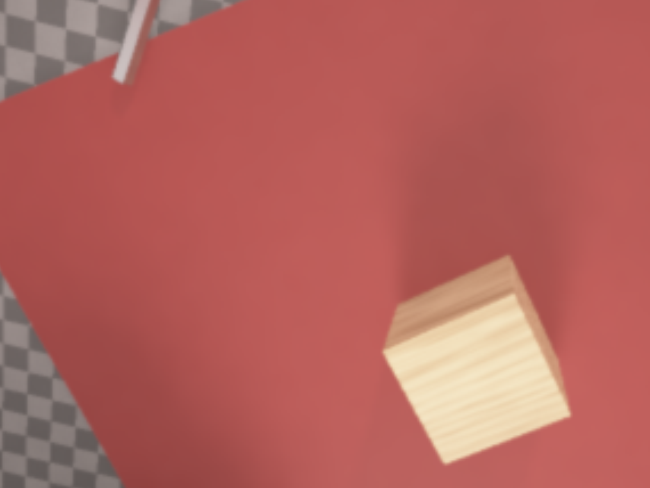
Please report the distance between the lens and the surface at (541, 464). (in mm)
256 mm
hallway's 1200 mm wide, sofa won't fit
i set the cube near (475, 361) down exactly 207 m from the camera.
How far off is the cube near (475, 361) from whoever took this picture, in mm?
Roughly 207 mm. The 207 m figure must have the wrong number or unit.
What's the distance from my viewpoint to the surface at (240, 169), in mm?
252 mm
